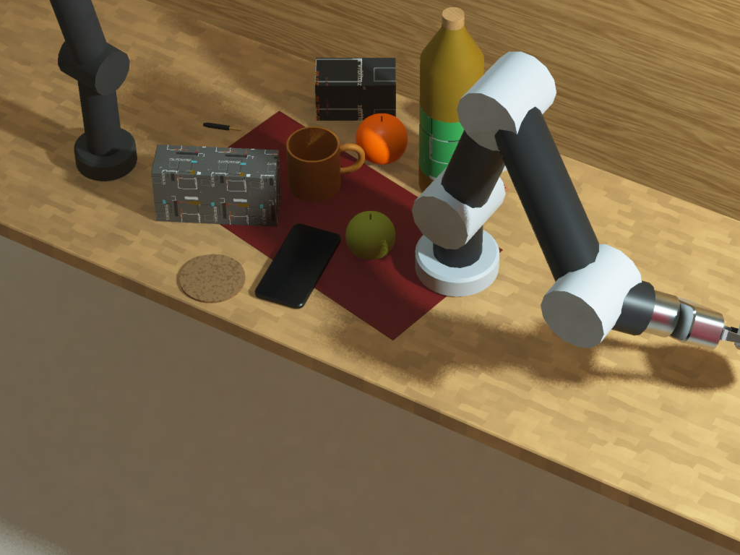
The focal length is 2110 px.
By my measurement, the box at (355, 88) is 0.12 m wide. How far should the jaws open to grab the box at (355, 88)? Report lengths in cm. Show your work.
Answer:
Real span = 12.0 cm, as given
No estimate is needed, so the answer is 12.0 cm.
